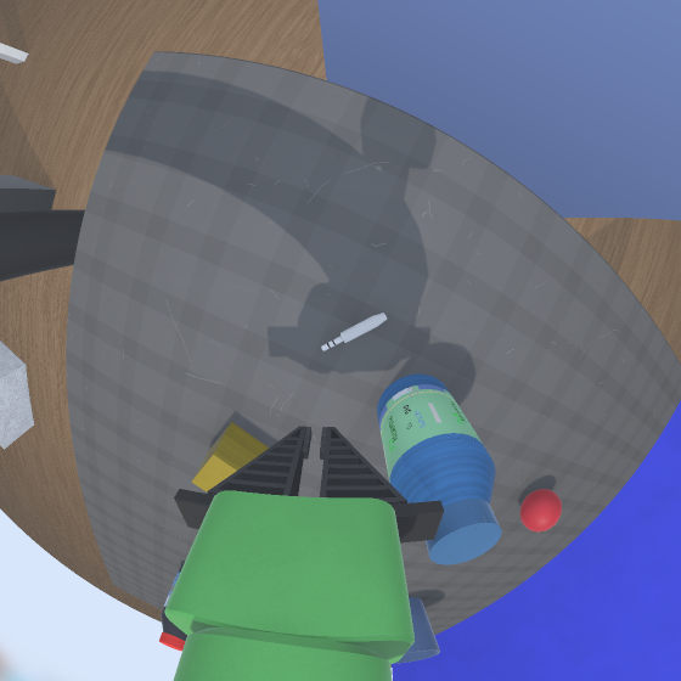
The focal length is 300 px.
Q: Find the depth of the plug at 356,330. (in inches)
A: 6.7 in
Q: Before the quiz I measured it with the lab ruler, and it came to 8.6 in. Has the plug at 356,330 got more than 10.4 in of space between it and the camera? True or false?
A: False
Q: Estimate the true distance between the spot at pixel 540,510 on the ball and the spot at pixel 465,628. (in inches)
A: 23.3 in
